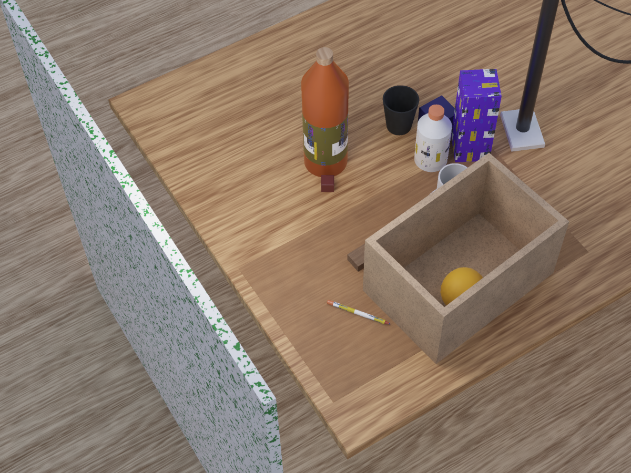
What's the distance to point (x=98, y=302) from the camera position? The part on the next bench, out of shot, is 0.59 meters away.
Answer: 2.82 meters.
